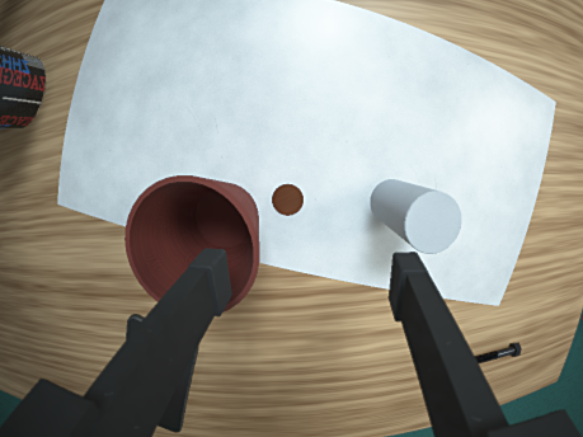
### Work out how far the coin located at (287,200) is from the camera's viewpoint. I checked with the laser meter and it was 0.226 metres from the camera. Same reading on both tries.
0.226 metres

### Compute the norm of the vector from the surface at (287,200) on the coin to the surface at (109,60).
0.199 metres

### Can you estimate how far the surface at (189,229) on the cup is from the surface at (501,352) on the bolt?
0.325 metres

